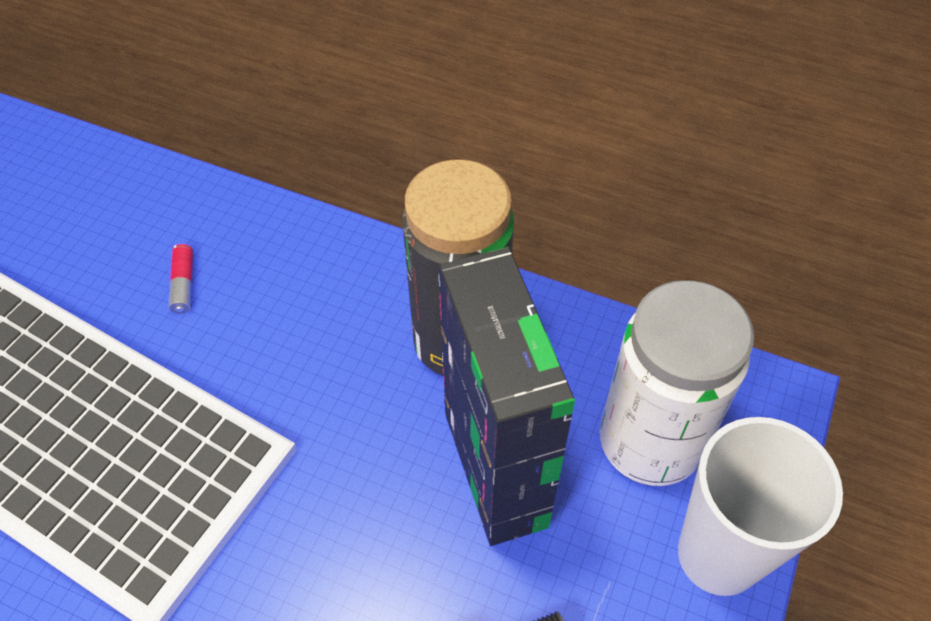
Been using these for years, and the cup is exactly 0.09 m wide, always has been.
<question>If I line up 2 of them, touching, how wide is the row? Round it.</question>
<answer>That would be 0.18 m.</answer>
